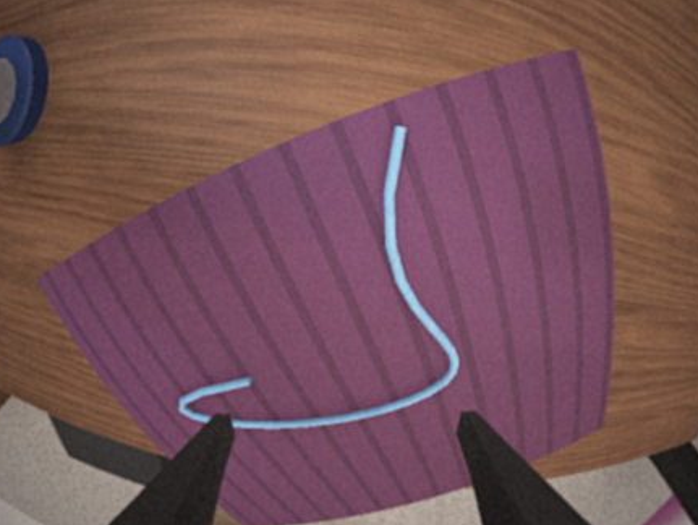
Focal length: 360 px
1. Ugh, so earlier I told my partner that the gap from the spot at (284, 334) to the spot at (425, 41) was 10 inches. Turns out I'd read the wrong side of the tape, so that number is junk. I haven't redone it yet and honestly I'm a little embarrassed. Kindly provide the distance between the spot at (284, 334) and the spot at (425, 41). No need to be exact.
9 inches or so.
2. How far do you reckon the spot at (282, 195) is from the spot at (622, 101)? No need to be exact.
About 10 inches.
